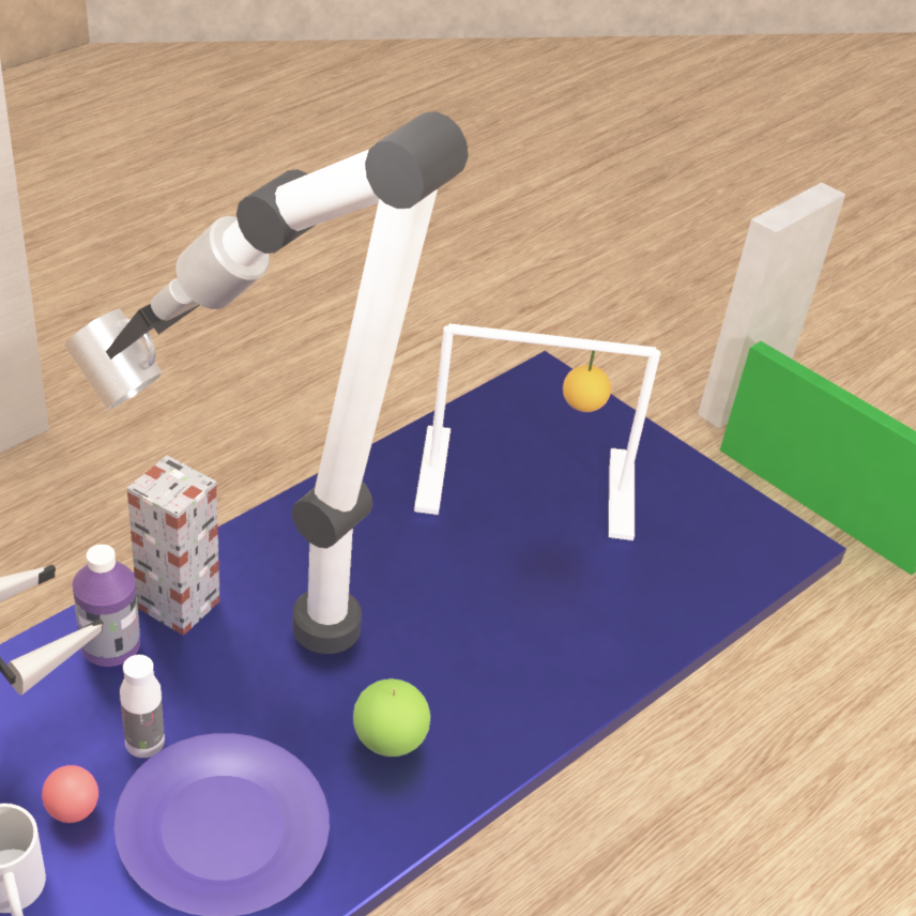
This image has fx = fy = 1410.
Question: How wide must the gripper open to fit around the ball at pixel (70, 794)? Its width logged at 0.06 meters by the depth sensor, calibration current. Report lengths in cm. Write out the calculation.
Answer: Actual span = 6.0 cm, as given
No estimate is needed, so the answer is 6.0 cm.
